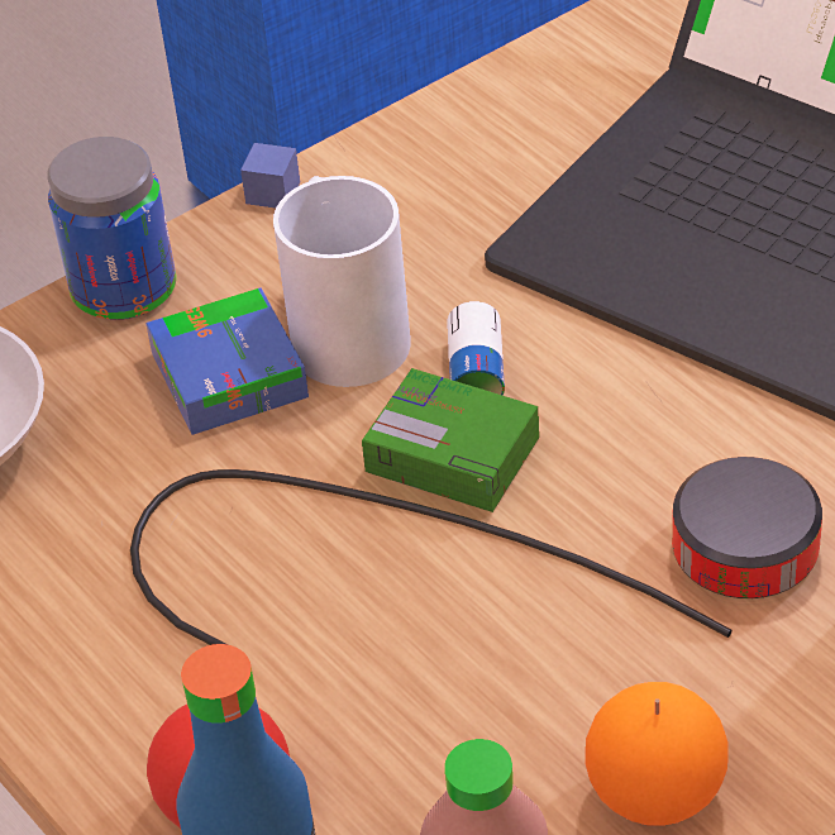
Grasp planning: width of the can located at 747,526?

0.08m

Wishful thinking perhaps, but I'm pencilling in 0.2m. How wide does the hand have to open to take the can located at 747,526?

0.08m

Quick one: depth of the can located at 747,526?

1.35m

